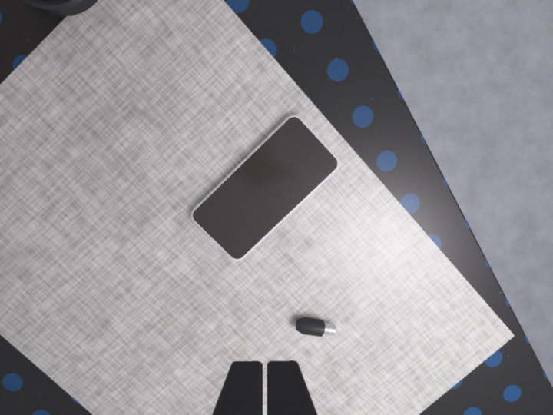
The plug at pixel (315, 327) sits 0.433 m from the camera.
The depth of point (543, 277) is 1.29 m.
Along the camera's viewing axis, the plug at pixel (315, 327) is 0.433 m out.
